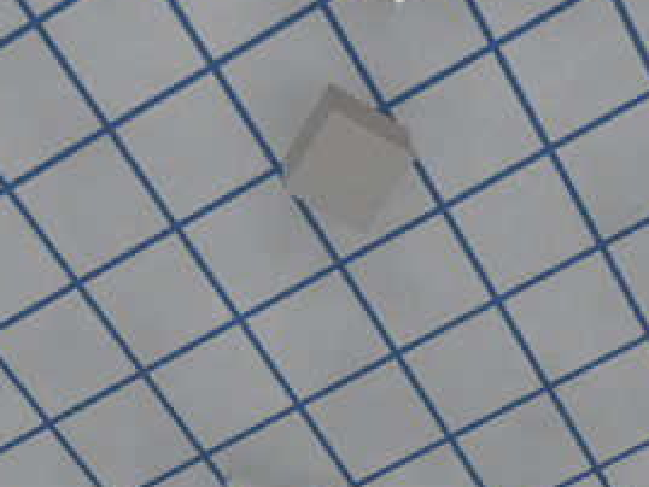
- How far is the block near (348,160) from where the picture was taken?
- I'd estimate 416 millimetres.
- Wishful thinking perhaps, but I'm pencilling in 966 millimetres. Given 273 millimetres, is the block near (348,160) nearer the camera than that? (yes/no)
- No
